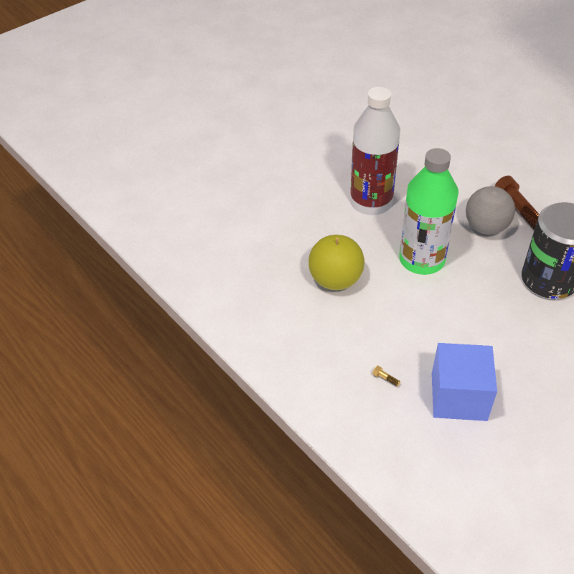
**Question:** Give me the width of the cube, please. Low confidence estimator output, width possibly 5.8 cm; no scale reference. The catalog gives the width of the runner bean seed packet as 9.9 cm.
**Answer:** 6.9 cm.

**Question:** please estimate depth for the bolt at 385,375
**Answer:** 90.9 cm.

